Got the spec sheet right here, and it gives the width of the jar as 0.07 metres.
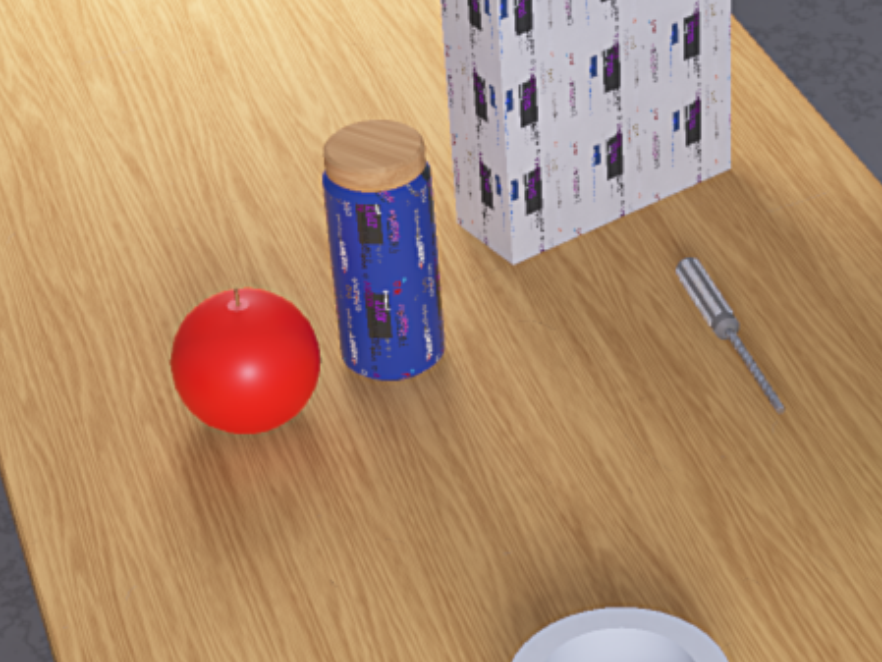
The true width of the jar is 0.07 metres.
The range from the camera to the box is 1.78 metres.
